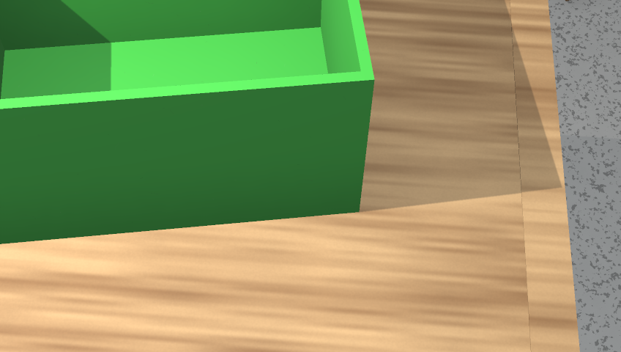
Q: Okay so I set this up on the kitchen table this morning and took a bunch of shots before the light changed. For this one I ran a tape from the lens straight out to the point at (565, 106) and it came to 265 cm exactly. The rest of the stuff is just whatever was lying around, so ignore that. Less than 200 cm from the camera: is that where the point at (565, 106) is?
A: nope
